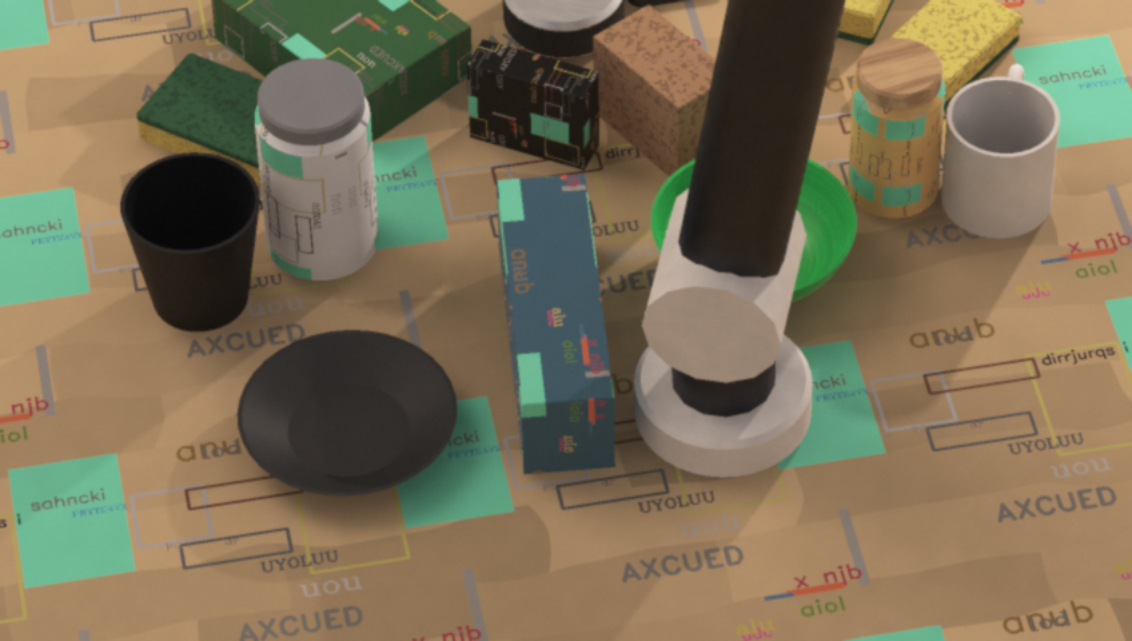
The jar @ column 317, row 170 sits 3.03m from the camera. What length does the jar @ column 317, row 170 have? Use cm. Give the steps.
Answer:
Depth = 303.0 cm (from the question)
Endpoints: (308, 58), (323, 280)
Apparent span = √((323 − 308)² + (280 − 58)²) = 223 px
Focal length ≈ 4460 px
Real span = depth × apparent span ÷ focal length = 303.0 × 223 ÷ 4460 = 15.2 cm
